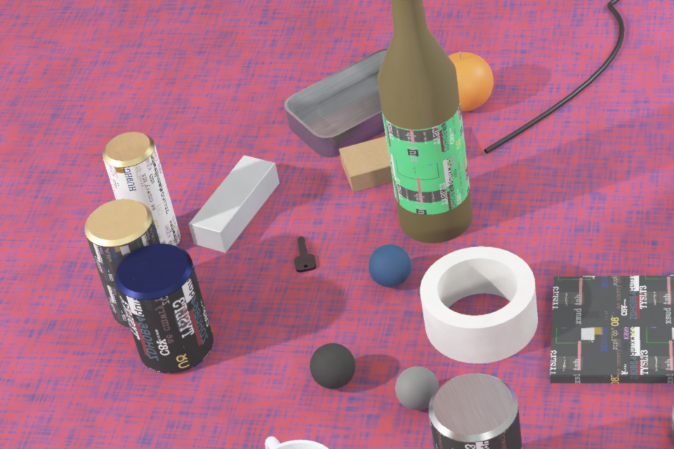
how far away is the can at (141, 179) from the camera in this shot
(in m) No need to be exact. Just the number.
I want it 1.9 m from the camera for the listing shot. 1.6
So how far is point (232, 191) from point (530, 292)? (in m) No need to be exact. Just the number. 0.4
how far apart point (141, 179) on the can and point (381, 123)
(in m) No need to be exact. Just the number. 0.3
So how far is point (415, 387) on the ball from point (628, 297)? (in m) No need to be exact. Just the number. 0.2
